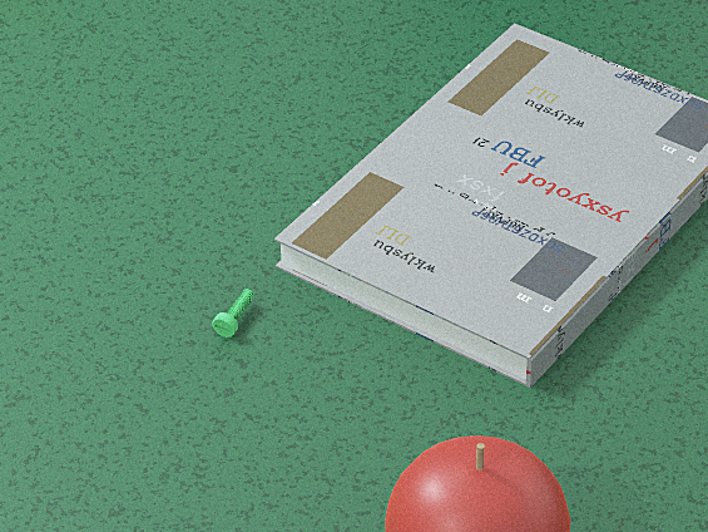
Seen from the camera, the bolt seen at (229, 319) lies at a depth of 0.942 meters.
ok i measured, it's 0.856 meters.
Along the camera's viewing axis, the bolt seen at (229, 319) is 0.856 meters out.
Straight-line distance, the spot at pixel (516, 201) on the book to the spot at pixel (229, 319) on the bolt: 0.115 meters.
